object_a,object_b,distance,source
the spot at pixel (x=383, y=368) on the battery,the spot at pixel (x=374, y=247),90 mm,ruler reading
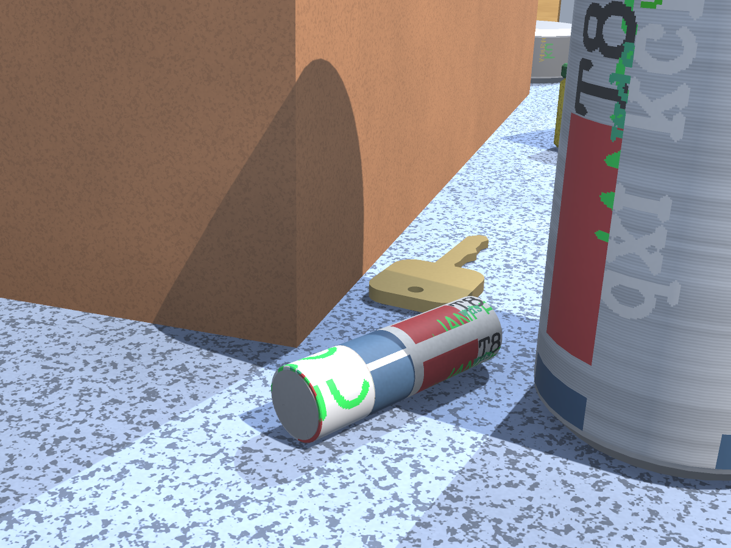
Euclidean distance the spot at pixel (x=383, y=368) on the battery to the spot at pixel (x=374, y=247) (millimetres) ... 90
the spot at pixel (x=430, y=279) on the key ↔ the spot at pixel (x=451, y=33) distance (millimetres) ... 119
